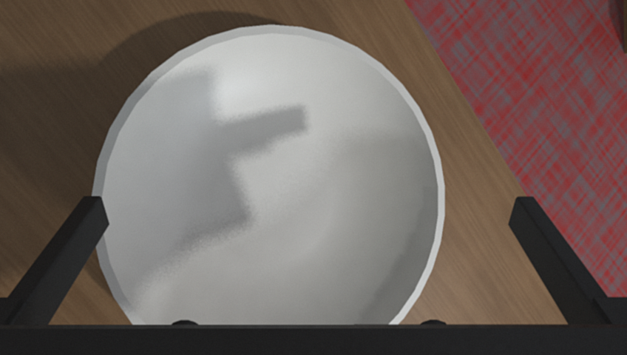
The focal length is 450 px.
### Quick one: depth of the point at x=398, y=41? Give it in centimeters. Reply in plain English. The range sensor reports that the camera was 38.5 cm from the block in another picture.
Maybe 20.3 cm.

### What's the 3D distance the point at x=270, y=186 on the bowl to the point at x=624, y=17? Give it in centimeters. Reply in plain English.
I'd say 21.5 cm.

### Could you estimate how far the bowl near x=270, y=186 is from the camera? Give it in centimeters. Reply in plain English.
It's roughly 18.4 cm from the lens.

